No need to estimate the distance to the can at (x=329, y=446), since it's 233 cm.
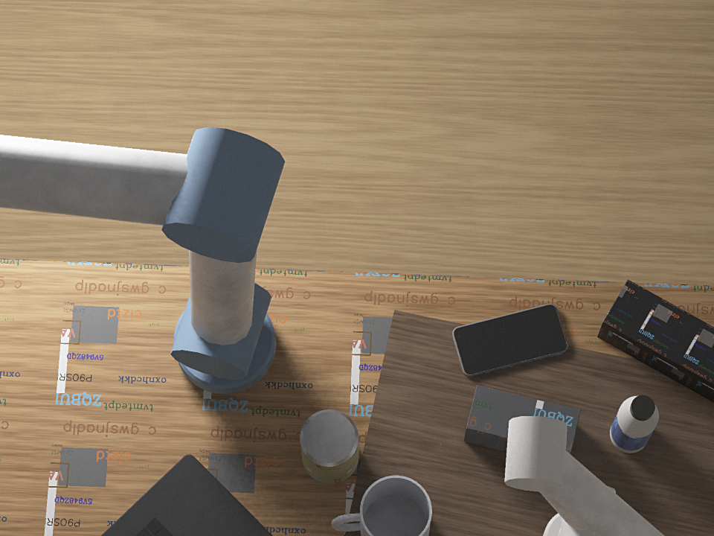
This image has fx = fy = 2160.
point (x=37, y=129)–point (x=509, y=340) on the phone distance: 101 cm
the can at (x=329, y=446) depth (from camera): 233 cm
